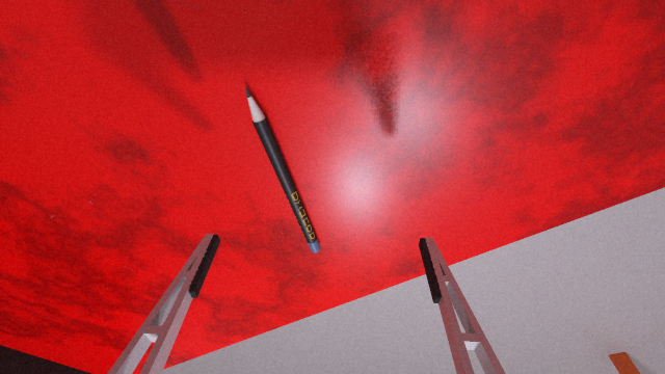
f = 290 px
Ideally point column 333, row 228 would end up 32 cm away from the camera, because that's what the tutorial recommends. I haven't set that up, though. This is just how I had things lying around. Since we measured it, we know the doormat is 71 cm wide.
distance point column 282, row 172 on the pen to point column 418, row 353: 258 cm
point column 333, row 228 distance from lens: 23 cm
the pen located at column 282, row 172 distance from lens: 19 cm
